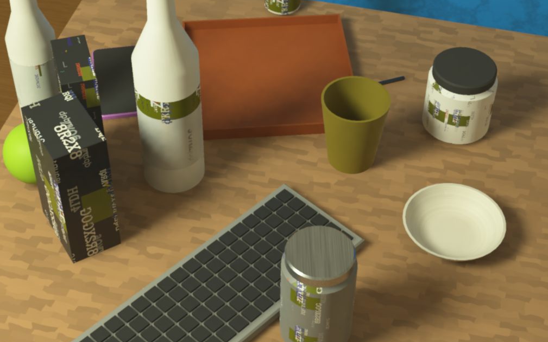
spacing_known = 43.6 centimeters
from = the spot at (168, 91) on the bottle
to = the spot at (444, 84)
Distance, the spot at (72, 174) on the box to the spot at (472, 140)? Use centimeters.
65

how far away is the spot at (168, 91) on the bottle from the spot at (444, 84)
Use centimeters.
43.6

